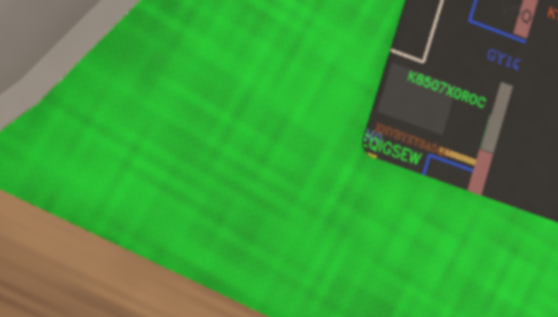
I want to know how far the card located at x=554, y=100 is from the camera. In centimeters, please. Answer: Depth: 21.9 cm.
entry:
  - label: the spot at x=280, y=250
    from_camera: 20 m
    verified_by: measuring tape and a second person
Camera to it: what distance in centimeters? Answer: It looks closer to 20.1 cm, so I'd double-check that 20 m.
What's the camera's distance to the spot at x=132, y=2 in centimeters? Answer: Looks like 17.3 cm.
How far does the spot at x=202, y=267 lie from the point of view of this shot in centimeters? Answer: About 19.6 cm from the camera.
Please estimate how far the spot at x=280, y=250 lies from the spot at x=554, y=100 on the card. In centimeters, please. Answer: It comes to 7.4 cm.
